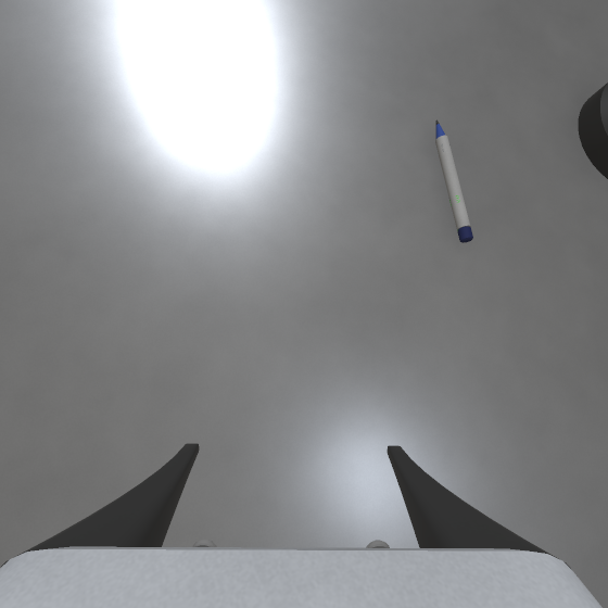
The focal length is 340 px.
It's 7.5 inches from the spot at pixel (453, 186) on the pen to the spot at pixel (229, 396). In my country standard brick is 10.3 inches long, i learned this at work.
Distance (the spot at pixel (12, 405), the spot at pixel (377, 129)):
10.5 inches
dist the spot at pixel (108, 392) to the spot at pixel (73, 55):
8.2 inches
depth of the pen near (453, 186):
8.7 inches
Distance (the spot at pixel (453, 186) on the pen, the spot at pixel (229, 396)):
7.5 inches
